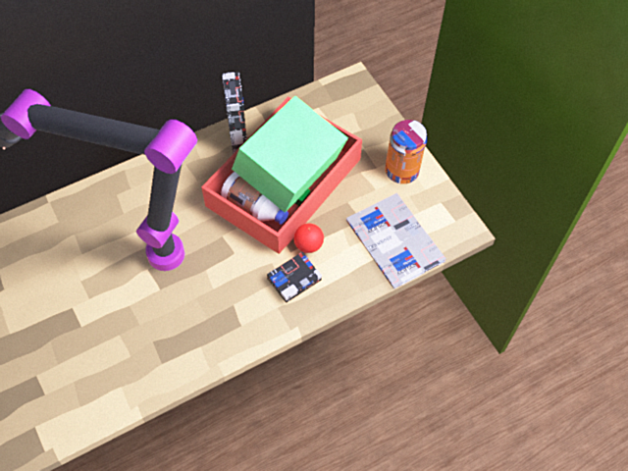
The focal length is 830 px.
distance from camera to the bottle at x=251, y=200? Approximately 1.72 metres.
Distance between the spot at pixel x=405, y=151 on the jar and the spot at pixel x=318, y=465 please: Approximately 1.13 metres.
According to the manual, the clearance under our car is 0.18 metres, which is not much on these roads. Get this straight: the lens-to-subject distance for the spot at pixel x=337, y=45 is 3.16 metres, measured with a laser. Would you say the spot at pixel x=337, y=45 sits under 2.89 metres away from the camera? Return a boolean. False
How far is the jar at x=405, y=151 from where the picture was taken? Approximately 1.67 metres.
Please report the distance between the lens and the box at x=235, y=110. Approximately 1.67 metres.
